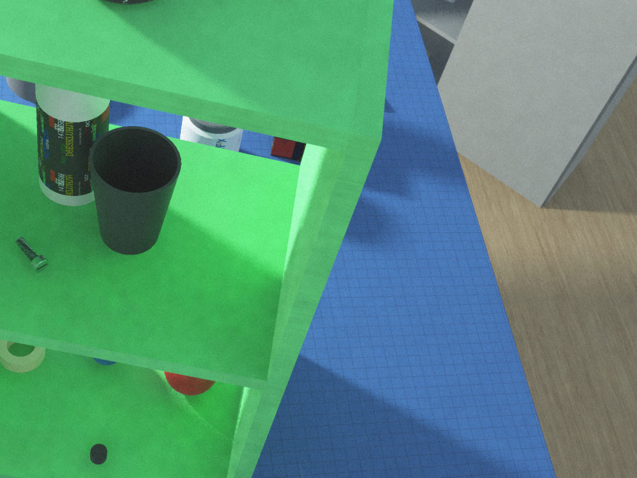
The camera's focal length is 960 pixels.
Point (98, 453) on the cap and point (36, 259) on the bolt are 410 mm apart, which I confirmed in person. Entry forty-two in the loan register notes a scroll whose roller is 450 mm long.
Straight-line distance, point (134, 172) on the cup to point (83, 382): 466 mm.
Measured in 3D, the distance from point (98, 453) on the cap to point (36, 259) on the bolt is 410 mm.
